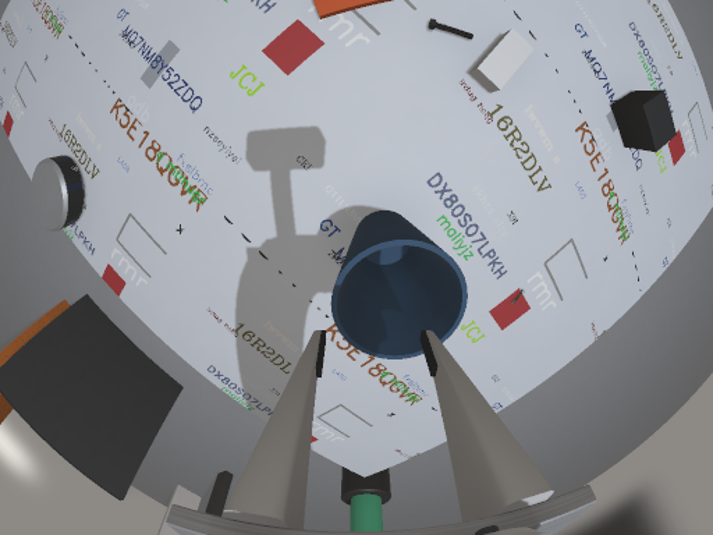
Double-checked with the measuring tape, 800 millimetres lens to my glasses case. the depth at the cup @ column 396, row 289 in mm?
231 millimetres
